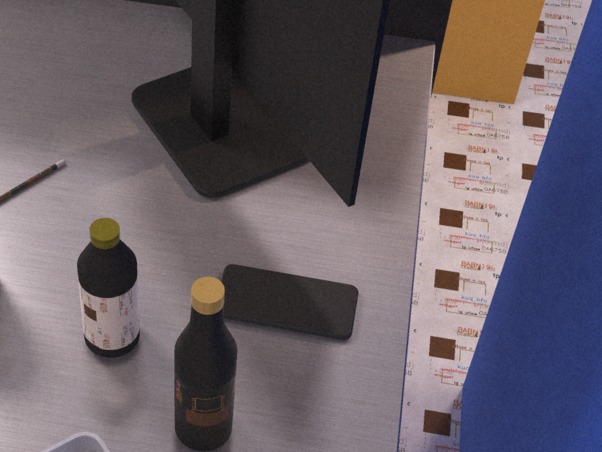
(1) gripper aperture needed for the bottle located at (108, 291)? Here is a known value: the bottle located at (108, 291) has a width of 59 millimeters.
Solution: 59 millimeters.
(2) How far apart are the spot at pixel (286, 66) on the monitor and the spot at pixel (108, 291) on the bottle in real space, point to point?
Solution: 313 millimeters.
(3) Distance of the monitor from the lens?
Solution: 1263 millimeters.
